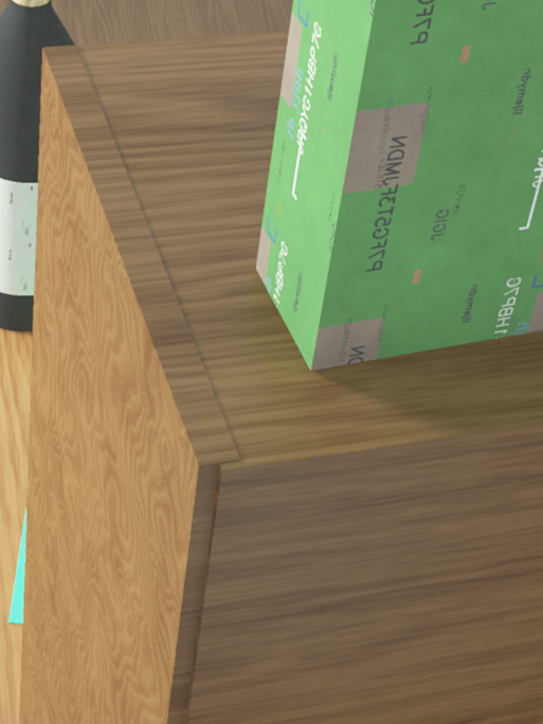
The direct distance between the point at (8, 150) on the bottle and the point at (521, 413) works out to 77.3 centimeters.
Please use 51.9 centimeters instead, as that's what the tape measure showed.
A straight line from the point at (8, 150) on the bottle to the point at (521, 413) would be 51.9 centimeters long.
